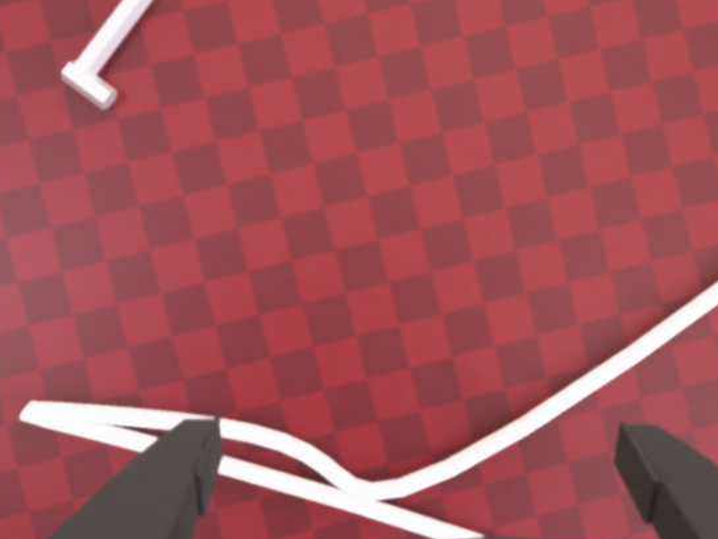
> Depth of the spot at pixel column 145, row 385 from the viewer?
22cm
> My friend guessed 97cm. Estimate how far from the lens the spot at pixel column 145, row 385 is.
22cm
